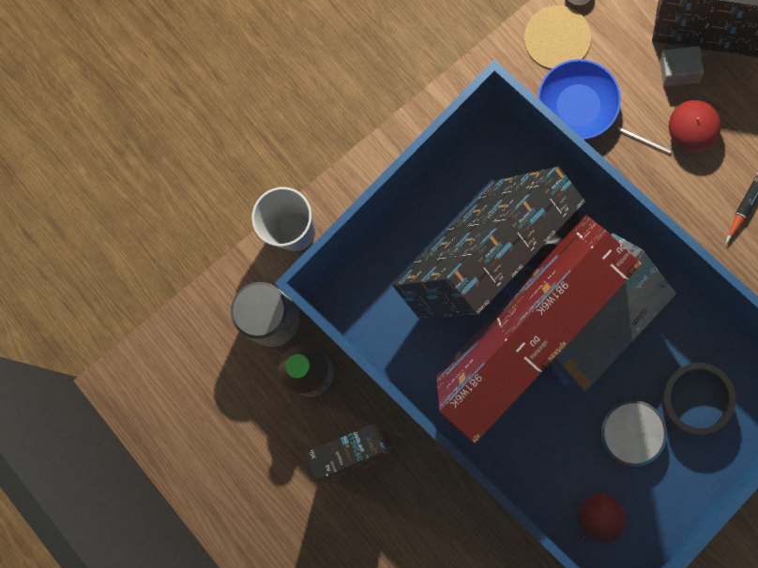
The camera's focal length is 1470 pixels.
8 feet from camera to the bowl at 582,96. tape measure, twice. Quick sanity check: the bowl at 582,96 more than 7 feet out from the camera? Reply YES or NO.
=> YES
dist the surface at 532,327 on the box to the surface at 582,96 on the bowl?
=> ~2 feet
